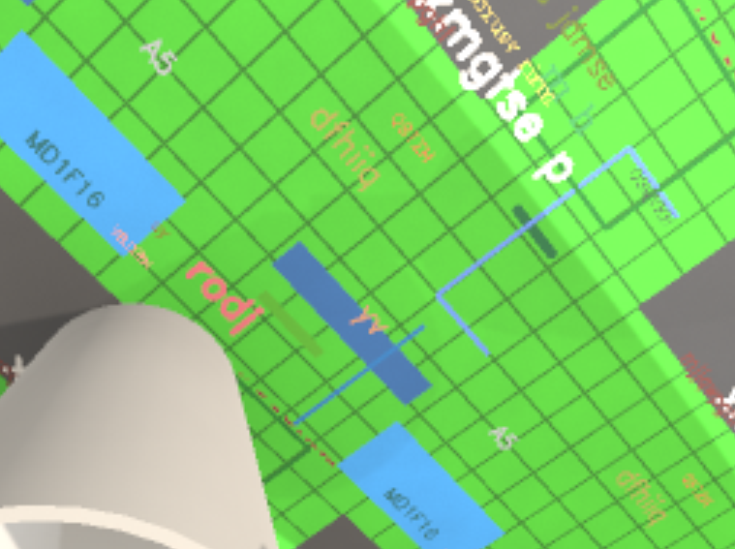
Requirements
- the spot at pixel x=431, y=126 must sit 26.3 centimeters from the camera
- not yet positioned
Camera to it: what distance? 21 centimeters
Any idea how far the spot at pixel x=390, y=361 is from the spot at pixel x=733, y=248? 10 centimeters
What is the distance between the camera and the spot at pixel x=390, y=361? 23.4 centimeters
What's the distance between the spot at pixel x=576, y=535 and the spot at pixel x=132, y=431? 17.9 centimeters
